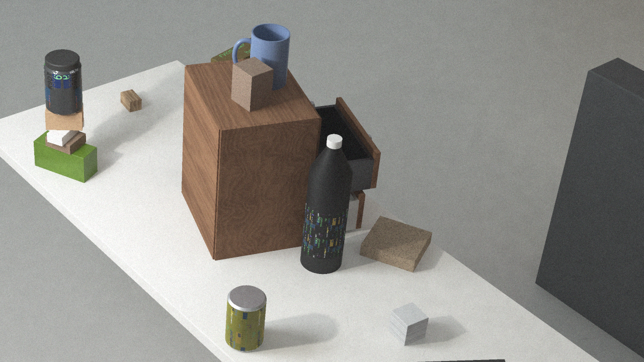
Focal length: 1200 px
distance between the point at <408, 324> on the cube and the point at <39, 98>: 8.9ft
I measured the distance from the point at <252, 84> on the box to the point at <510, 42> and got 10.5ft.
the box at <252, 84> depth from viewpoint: 7.7ft
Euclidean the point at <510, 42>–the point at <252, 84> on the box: 10.5ft
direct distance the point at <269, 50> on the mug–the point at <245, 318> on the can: 1.8ft
